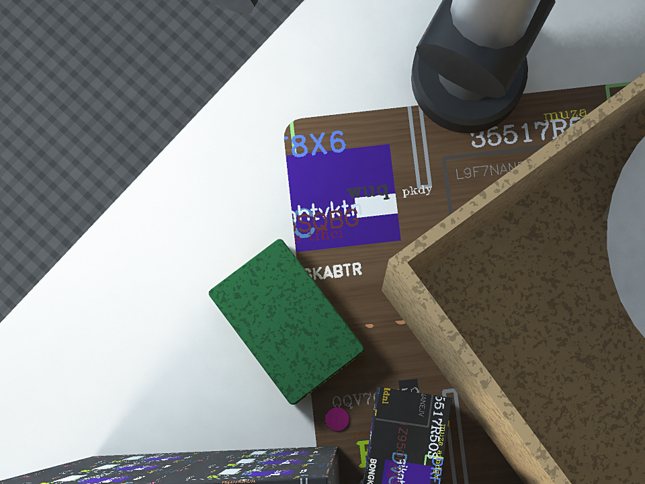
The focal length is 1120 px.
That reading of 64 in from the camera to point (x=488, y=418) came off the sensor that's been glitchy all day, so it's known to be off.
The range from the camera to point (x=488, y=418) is 30.9 in.
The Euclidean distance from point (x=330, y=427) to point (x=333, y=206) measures 7 in.
